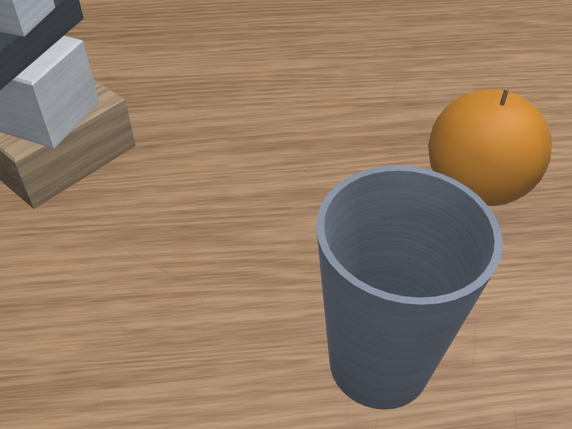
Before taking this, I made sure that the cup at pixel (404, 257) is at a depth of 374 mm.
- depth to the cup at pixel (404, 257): 374 mm
